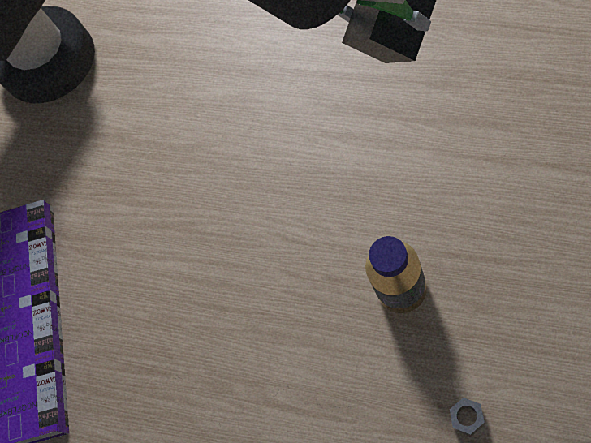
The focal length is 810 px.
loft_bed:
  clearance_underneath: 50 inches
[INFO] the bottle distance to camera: 25.3 inches
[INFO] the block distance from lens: 20.2 inches
